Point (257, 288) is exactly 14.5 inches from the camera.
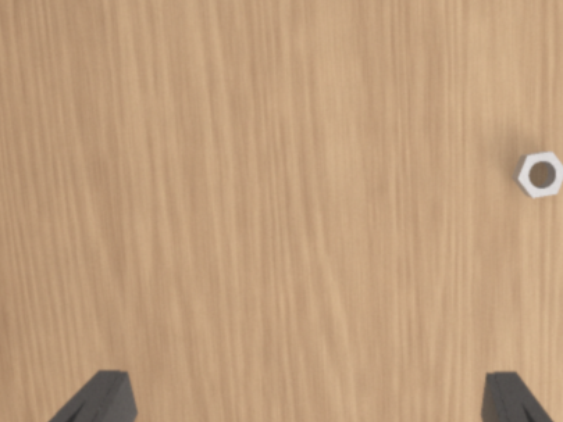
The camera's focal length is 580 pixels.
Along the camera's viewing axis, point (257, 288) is 14.5 inches out.
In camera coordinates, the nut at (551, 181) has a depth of 13.2 inches.
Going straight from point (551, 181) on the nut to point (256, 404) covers 9.2 inches.
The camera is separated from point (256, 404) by 14.9 inches.
